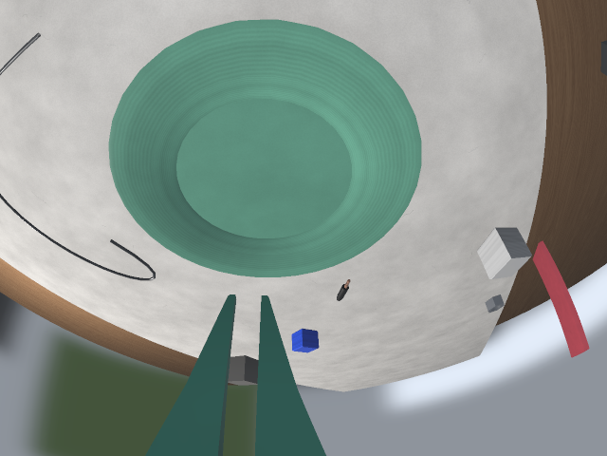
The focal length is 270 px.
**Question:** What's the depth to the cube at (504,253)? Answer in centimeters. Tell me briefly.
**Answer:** 21.8 centimetres, roughly.

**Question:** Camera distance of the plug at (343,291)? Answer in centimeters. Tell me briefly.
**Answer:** About 28.6 centimetres.

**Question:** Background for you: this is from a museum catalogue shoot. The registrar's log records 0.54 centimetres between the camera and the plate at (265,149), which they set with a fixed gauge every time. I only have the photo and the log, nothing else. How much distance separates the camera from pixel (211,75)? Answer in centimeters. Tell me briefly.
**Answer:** The camera is 11.1 centimetres from pixel (211,75).

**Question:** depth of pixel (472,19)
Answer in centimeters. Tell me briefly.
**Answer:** I'd say 9.7 centimetres.

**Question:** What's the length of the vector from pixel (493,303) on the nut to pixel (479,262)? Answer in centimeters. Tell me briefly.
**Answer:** Straight line: 16.7 centimetres.

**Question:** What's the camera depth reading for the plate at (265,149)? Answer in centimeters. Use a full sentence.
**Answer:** Roughly 15.5 centimetres. The 0.54 centimetres figure must have the wrong number or unit.

